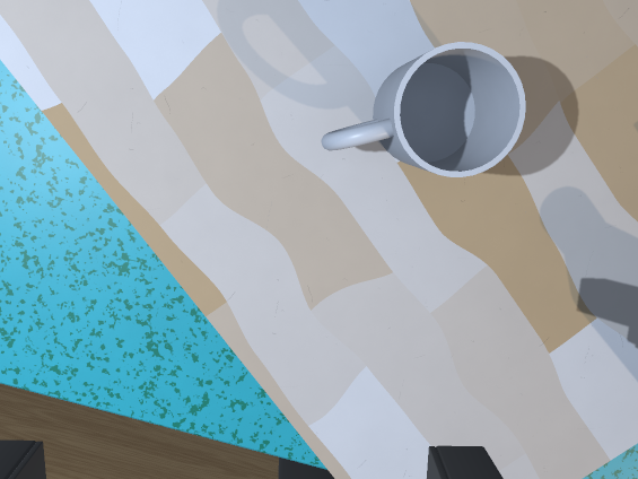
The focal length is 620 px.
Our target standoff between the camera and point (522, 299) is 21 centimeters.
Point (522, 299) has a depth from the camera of 42 centimeters.
